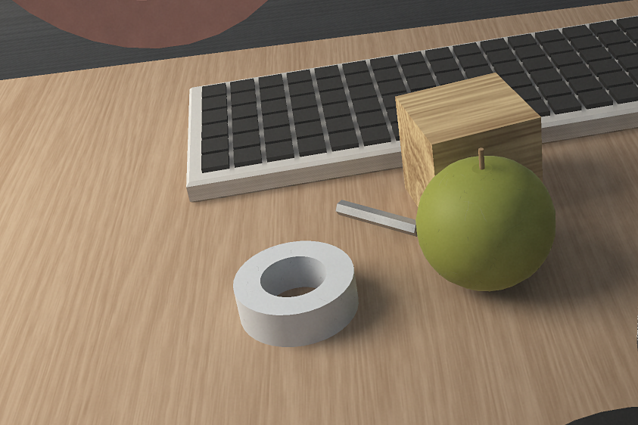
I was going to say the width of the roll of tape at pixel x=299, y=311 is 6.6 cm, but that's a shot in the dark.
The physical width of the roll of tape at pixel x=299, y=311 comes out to 5.6 cm.
